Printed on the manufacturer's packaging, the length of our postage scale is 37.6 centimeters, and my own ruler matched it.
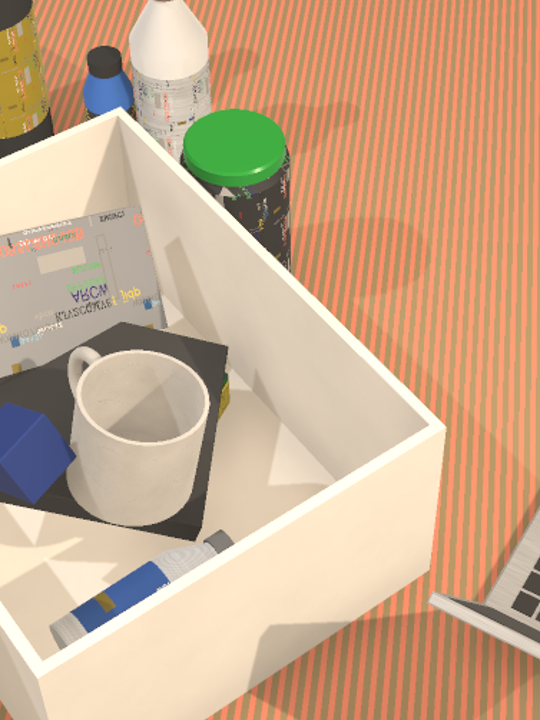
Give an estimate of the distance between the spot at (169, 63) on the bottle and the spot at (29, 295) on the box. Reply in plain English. The distance is about 28.2 centimeters.
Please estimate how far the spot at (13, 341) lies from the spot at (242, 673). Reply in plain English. It's about 29 centimeters.
